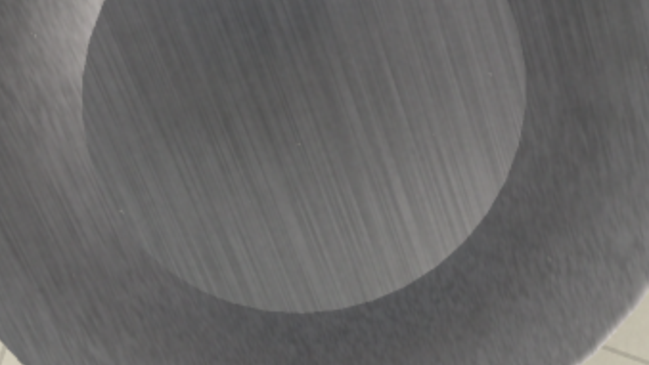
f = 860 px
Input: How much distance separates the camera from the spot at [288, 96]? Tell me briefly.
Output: Depth: 219mm.
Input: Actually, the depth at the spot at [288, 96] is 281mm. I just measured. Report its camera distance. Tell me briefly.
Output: Based on your figure, 281mm.
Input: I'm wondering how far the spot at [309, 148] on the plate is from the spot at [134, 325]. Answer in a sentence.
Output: It comes to 86mm.
